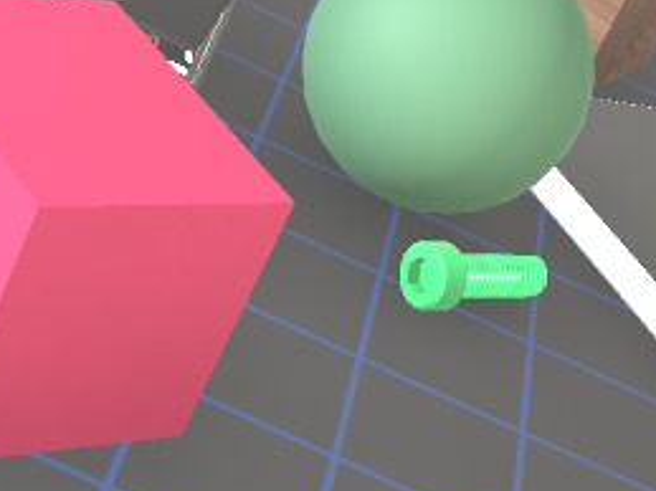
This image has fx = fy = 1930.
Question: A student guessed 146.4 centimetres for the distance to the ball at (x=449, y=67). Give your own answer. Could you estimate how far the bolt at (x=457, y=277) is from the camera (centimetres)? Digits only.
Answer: 34.6

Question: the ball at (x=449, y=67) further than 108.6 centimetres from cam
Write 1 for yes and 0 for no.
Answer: 0

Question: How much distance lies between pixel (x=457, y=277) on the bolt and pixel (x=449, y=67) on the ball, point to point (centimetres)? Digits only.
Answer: 3.8

